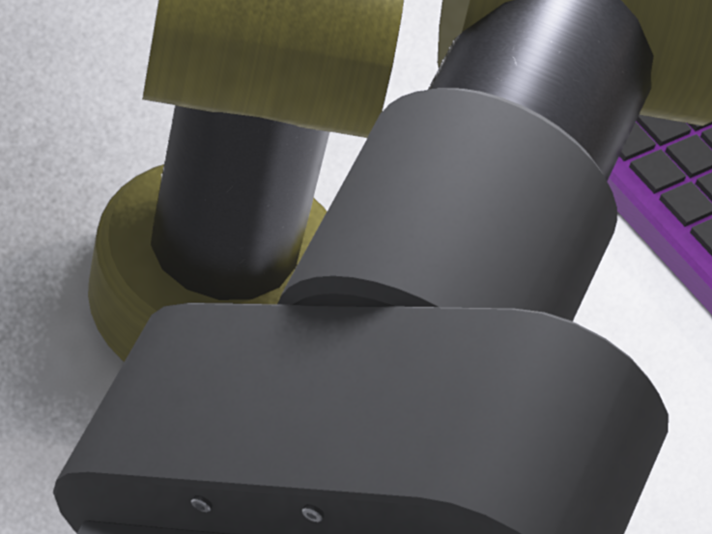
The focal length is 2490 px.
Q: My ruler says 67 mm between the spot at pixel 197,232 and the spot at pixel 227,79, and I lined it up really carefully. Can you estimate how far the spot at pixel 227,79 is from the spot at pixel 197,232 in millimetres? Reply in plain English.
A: 67 mm, going by the figure you gave.
